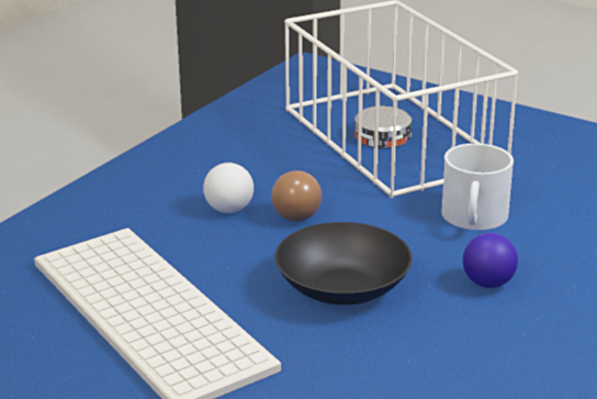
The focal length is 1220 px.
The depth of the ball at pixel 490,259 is 4.7 feet.
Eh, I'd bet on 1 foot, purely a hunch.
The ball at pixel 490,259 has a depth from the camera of 4.7 feet.
